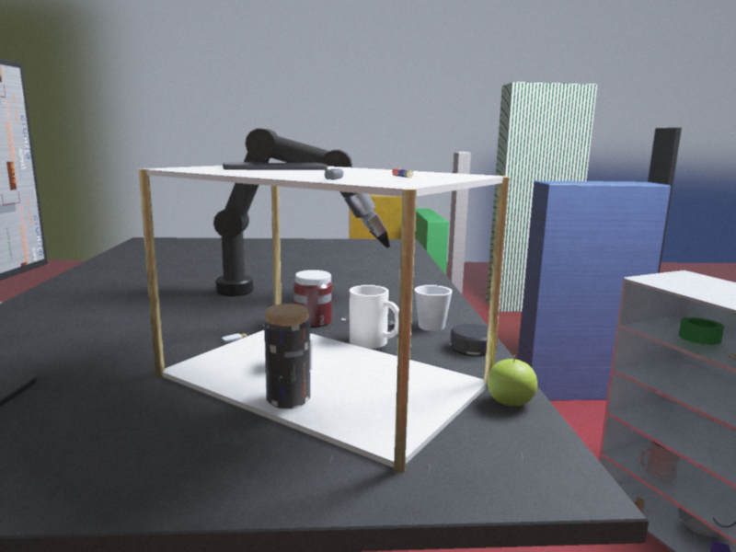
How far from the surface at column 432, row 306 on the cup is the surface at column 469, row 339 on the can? The distance is about 13.5 centimetres.
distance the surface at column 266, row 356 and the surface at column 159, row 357 I get 22 centimetres.
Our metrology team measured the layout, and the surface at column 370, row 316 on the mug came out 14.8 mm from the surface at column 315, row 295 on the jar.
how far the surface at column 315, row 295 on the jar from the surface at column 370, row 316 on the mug I think there's been a mix-up: it looks like 14.8 centimetres, not 14.8 mm.
